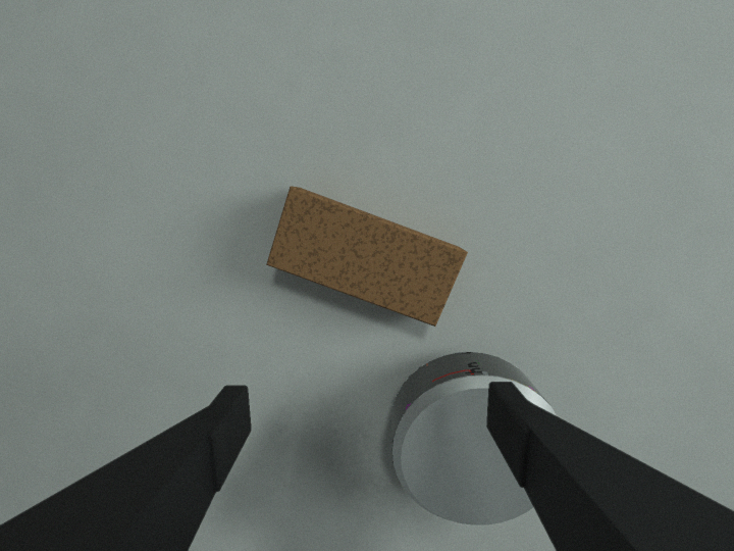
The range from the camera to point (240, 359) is 203 mm.
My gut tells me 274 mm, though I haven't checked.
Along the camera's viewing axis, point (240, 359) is 203 mm out.
